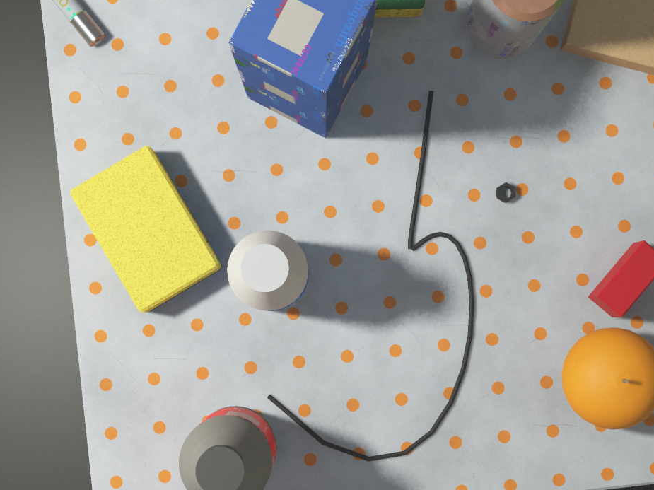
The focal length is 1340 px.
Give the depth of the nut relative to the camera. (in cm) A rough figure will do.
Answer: approx. 97 cm
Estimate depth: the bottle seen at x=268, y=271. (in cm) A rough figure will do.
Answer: approx. 83 cm
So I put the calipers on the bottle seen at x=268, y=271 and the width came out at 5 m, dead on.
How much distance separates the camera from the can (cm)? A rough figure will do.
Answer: approx. 85 cm
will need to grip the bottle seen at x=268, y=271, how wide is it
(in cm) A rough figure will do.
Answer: About 5 cm, going by the photo. Is 5 m a typo?
